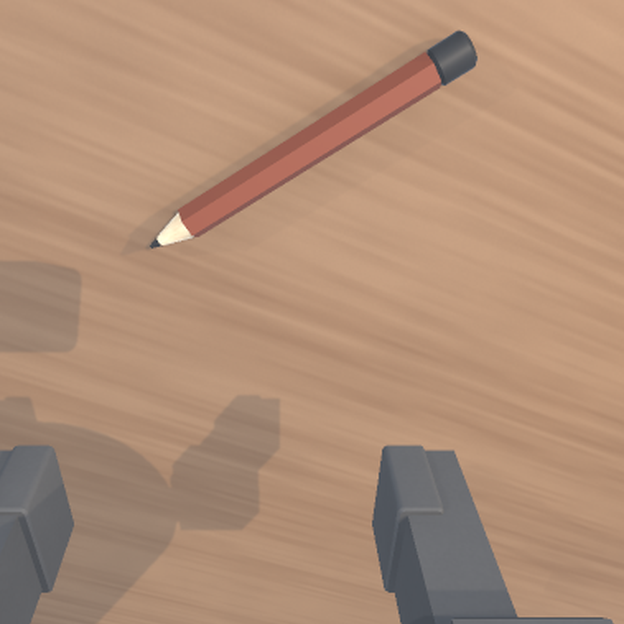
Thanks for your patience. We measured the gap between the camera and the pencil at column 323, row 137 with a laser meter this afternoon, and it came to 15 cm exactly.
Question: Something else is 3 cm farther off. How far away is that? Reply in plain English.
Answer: That comes to 18 cm.

